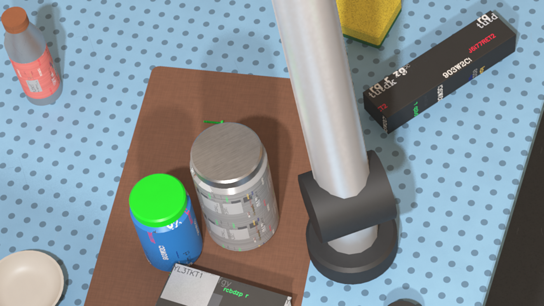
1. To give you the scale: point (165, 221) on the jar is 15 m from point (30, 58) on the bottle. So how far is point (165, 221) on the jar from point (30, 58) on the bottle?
Roughly 0.3 m. The 15 m figure must have the wrong number or unit.
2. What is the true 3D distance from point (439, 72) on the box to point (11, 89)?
0.53 m
